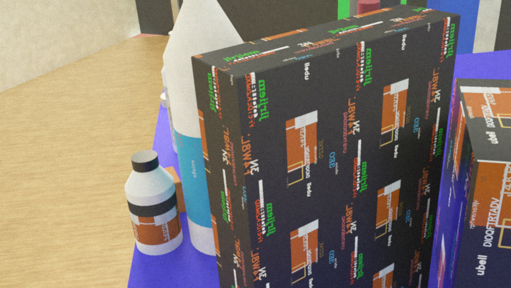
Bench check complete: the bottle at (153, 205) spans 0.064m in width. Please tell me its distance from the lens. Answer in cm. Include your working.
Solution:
Actual size ~ 6.4 cm (given)
Edge pixels: (128, 207), (176, 197)
Size in pixels = sqrt((176 - 128)**2 + (207 - 197)**2) = 49 px
Focal length ~ 500 px
Depth = focal length * actual size / size in pixels = 500 * 6.4 / 49 = 65.3 cm
